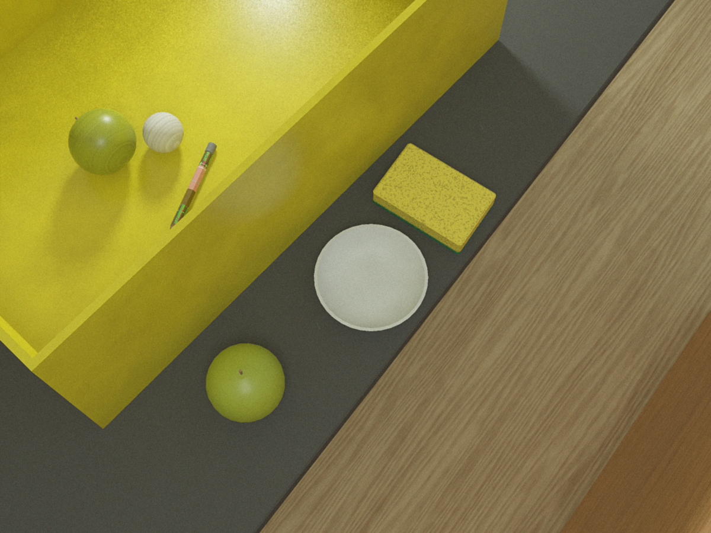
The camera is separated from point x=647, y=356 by 1.745 meters.
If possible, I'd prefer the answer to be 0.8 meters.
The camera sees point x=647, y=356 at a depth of 1.745 meters.
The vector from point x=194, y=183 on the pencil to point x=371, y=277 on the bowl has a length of 0.212 meters.
